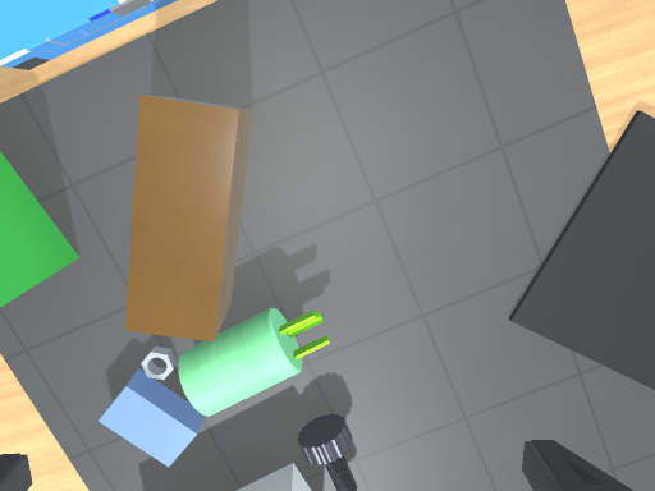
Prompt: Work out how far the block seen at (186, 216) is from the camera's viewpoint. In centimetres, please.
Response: 19.2

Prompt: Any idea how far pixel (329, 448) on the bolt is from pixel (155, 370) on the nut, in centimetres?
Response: 8.7

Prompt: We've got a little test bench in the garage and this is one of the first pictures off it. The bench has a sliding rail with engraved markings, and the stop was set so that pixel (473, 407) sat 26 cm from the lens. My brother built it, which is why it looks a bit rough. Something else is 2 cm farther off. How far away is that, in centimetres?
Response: 28

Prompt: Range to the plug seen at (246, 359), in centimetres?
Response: 21.7

